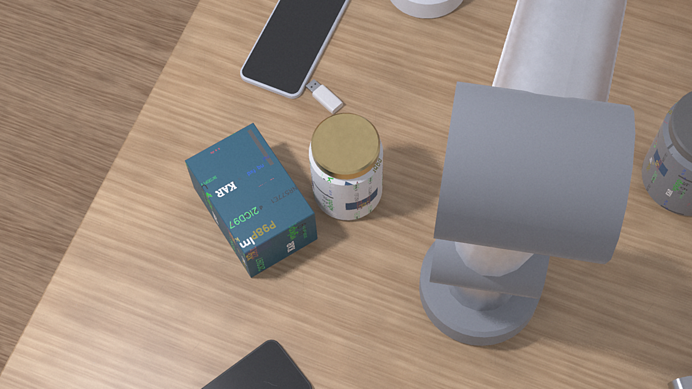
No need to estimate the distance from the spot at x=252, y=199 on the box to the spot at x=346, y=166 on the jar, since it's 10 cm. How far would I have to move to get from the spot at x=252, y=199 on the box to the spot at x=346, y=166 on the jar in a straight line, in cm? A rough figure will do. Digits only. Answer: 10
